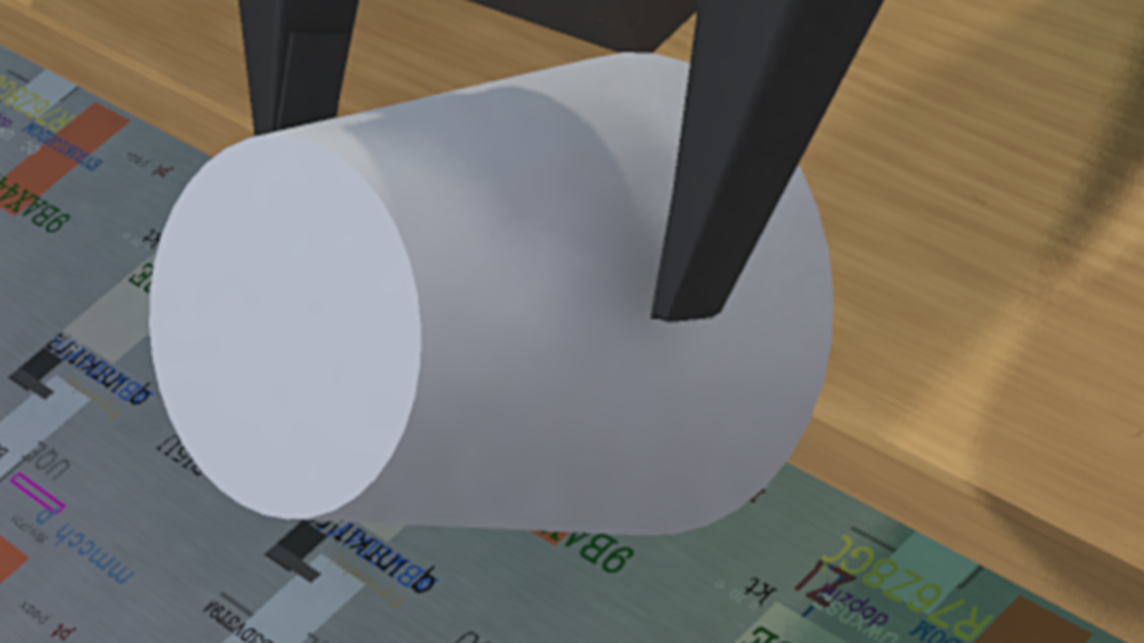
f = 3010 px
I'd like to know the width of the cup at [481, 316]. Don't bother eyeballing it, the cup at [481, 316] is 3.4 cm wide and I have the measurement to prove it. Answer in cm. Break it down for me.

Actual size = 3.4 cm (given)
So the width is 3.4 cm.
